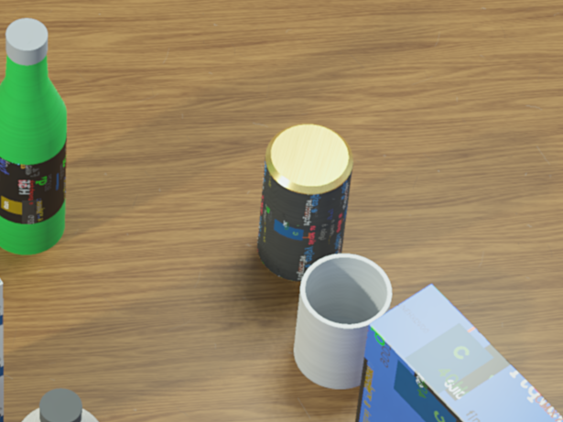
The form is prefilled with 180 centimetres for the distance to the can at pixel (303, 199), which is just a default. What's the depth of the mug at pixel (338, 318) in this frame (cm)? About 268 centimetres
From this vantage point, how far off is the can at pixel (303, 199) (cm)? About 261 centimetres
